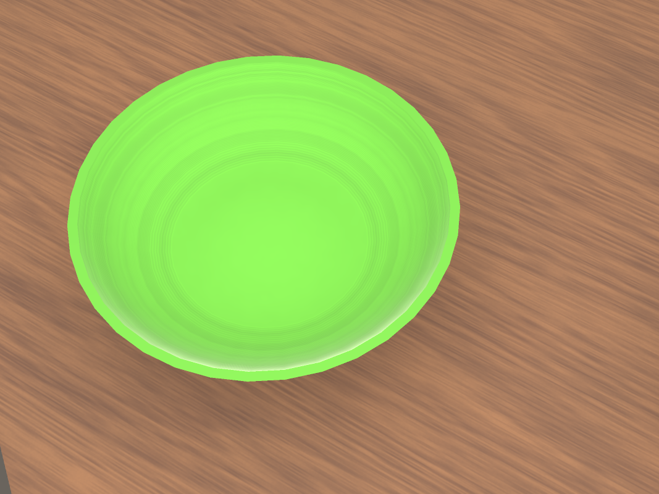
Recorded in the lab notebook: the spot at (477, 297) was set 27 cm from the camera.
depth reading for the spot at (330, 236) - 28 cm
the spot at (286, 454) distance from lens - 25 cm
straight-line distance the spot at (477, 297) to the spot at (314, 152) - 6 cm
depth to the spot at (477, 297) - 27 cm
